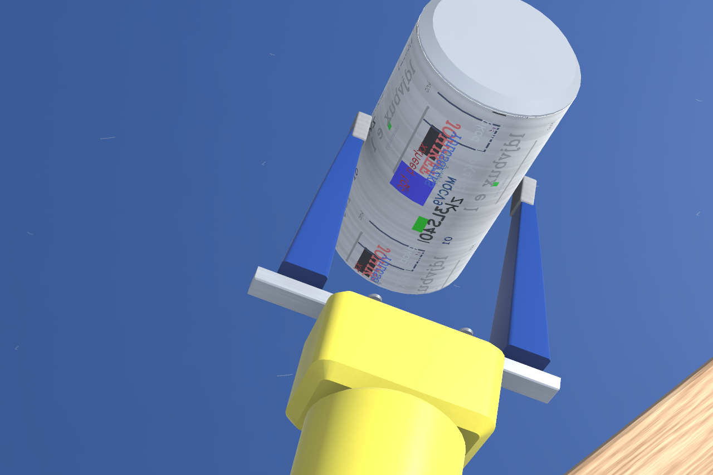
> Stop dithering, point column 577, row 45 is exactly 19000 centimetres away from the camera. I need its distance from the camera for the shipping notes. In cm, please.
About 143.2 centimetres, going by the photo. Is 19000 centimetres a typo?
